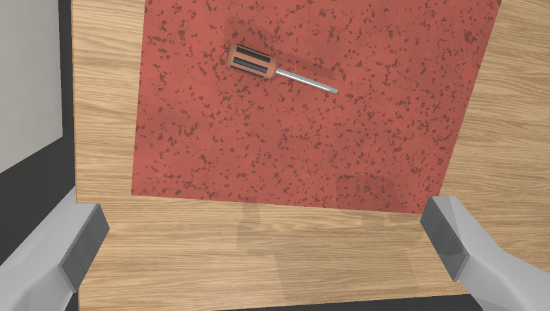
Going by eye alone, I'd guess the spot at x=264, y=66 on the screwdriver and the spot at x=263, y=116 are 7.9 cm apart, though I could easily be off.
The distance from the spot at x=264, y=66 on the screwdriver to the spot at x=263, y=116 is 5.9 cm.
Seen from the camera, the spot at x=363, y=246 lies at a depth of 43.8 cm.
